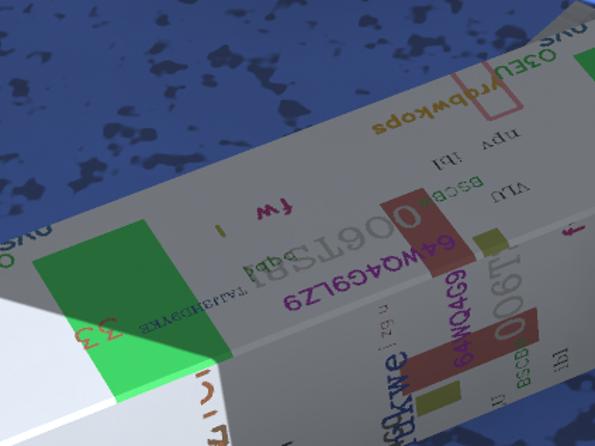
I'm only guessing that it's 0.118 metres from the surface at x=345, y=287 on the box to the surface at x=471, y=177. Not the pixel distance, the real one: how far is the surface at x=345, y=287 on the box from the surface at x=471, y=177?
Close to 0.032 metres.

